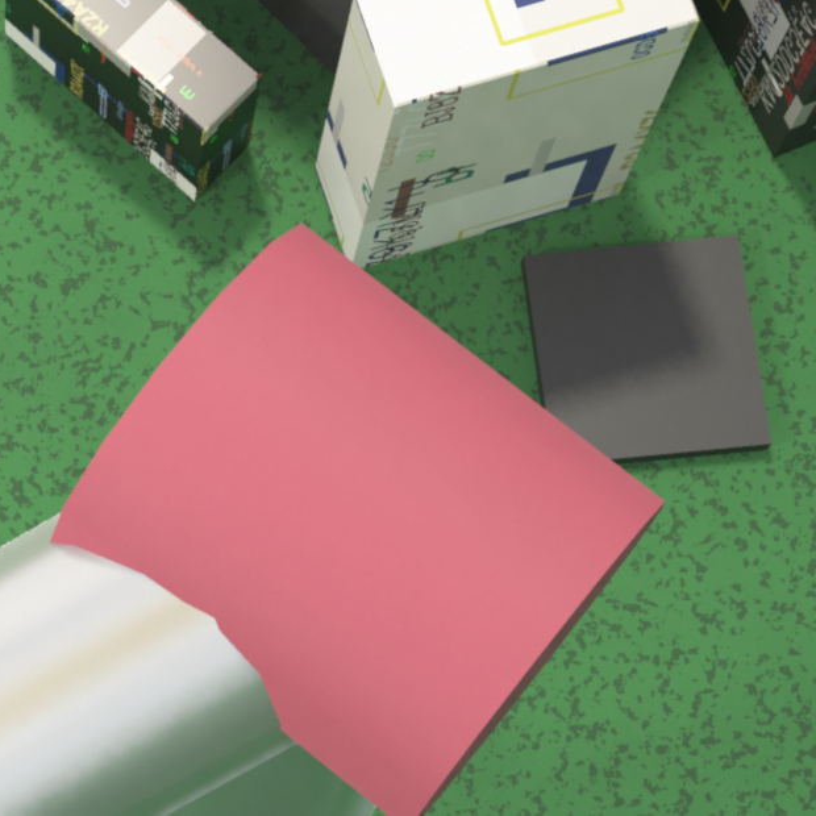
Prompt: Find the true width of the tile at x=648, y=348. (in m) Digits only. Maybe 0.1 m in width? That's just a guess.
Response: 0.07

